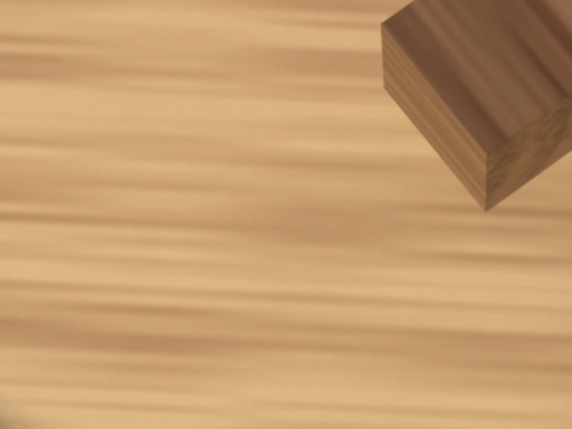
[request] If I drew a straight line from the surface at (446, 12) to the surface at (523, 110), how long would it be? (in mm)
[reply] 23 mm
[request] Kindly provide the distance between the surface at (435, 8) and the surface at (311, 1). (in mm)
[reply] 42 mm
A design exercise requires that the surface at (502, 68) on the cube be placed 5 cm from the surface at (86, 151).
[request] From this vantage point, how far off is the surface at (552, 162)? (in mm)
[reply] 682 mm
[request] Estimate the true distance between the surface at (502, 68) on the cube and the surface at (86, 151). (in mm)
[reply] 83 mm
